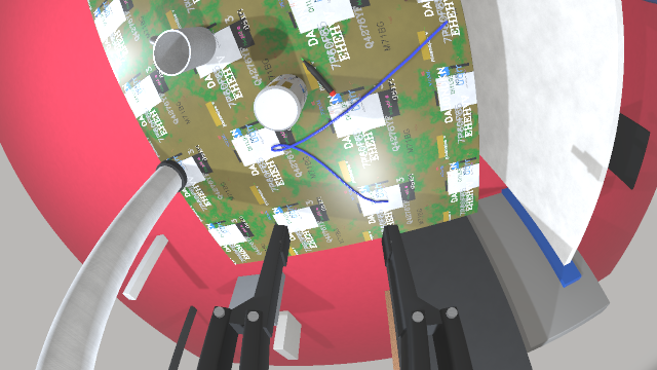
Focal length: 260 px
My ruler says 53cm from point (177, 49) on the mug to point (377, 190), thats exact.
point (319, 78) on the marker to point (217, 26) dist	23cm
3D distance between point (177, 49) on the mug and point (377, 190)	53cm
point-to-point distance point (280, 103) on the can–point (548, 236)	67cm
